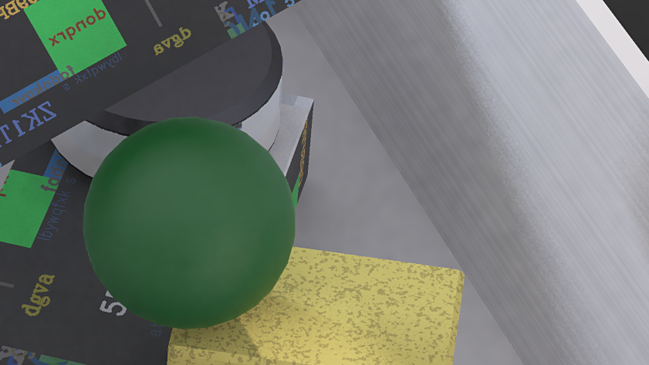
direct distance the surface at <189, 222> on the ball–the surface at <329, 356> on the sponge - 0.073 meters.
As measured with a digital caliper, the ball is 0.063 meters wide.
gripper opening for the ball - 0.063 meters.
